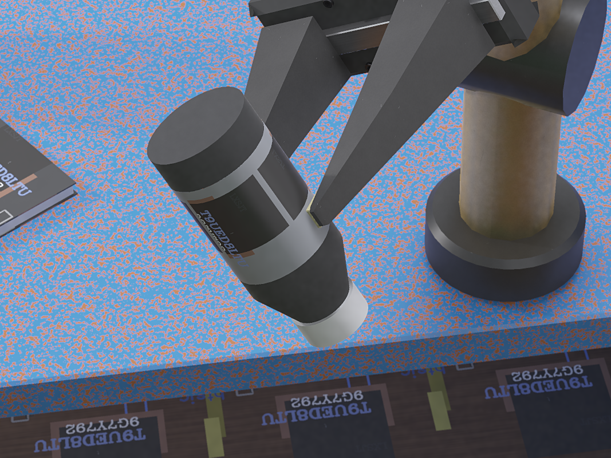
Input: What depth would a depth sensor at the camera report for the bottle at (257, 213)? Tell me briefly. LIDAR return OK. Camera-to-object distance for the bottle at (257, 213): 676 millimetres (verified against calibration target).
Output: The bottle at (257, 213) has a depth from the camera of 676 millimetres.
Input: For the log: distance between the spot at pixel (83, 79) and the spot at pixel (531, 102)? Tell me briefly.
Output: The spot at pixel (83, 79) and the spot at pixel (531, 102) are 314 millimetres apart.
